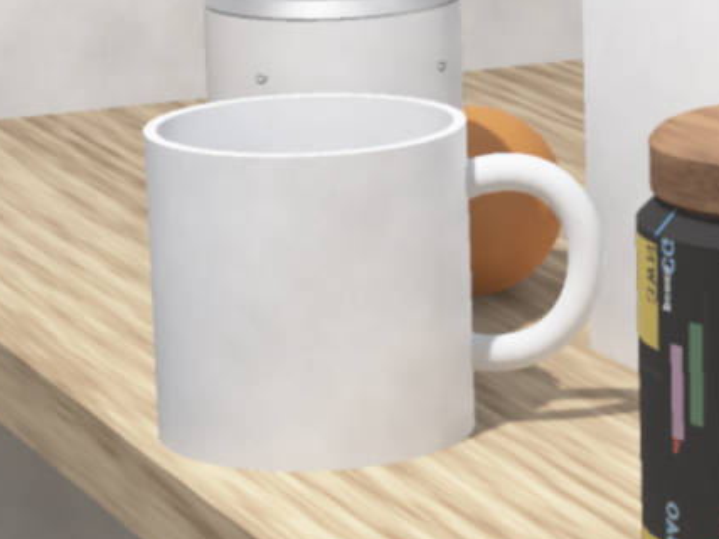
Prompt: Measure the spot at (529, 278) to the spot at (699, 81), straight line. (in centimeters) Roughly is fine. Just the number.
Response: 19

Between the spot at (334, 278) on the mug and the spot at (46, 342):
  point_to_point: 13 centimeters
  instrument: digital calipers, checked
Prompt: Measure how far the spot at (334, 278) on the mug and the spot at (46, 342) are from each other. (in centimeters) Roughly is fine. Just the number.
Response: 13

